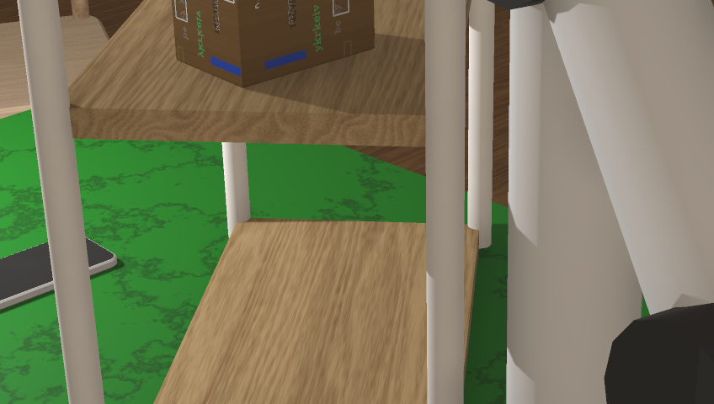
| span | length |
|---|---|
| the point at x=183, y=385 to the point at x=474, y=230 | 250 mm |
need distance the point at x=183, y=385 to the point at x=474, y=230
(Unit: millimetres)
250 mm
